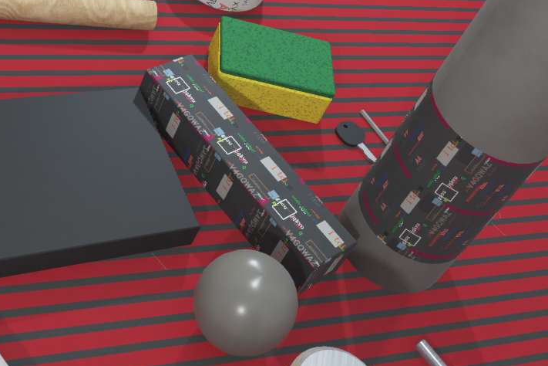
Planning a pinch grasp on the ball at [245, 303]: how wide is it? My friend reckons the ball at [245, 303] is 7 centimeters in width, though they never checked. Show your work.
Distance from the camera ≈ 59.6 cm
Edge pixels: (193, 303), (297, 303)
Apparent span = 297 - 193 = 104 px
Focal length ≈ 960 px
True span = distance from the camera · apparent span / focal length = 59.6 · 104 / 960 = 6.5 cm
